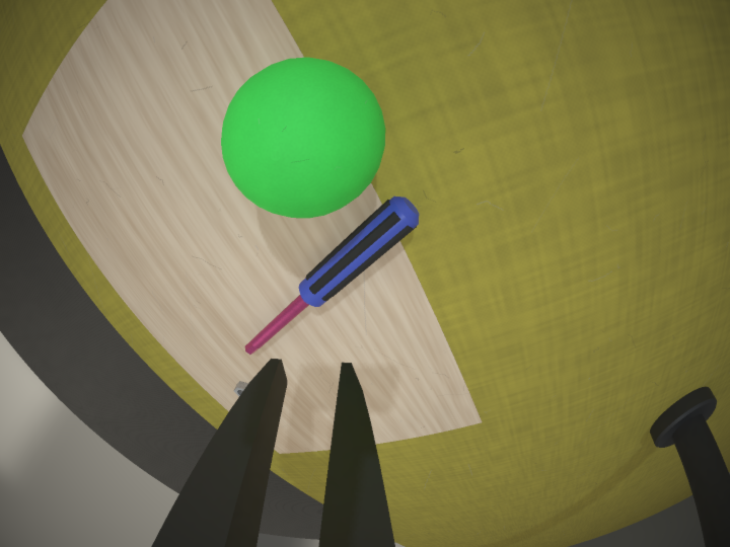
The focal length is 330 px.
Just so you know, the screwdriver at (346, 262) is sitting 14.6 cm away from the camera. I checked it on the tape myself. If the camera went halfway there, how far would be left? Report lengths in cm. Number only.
7.3
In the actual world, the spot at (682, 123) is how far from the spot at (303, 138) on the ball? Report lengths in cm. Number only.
18.4
